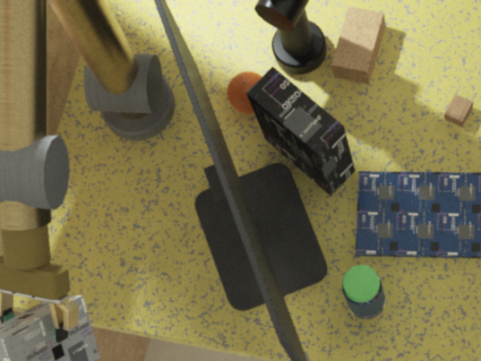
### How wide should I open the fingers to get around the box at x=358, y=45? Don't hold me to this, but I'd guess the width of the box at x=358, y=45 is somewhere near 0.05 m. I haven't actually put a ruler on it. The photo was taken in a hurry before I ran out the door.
roughly 0.07 m

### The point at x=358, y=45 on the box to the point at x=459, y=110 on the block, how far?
roughly 0.2 m

